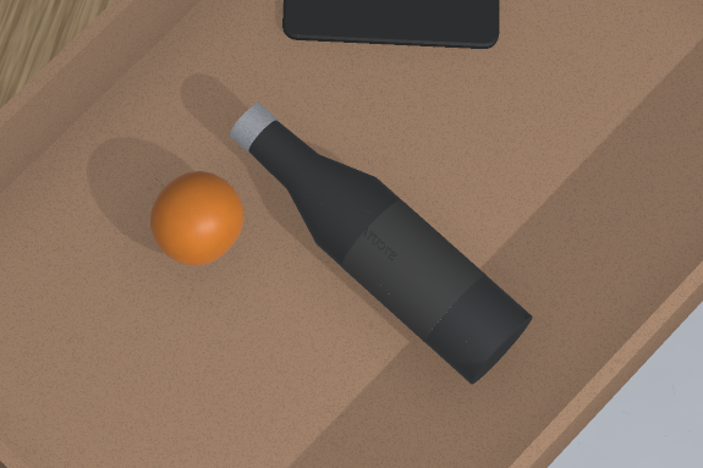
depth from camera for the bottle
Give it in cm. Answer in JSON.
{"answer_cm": 192}
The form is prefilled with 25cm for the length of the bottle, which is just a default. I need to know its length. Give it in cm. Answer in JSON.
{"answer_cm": 24}
